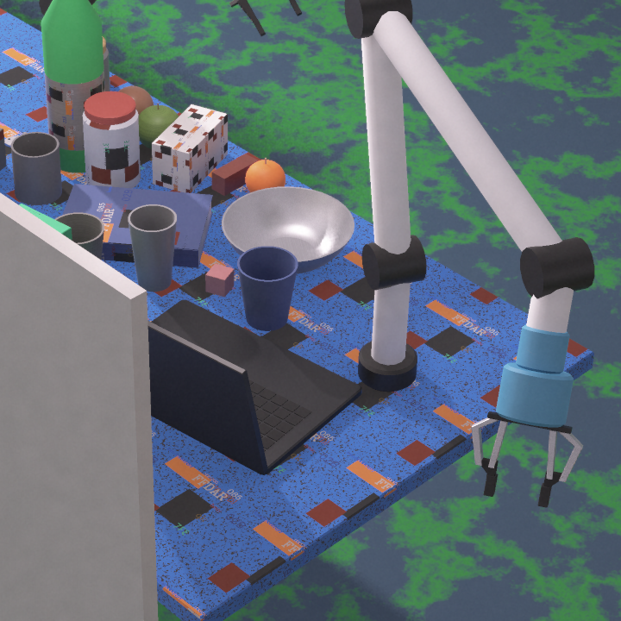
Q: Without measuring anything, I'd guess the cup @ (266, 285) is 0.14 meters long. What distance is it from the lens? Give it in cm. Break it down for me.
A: Physical size ~ 11.5 cm
Edge pixels: (255, 329), (271, 246)
Apparent size = sqrt((271 - 255)**2 + (329 - 246)**2) = 85 px
Focal length ~ 1890 px
Distance = focal length * physical size / apparent size = 1890 * 11.5 / 85 = 255.7 cm
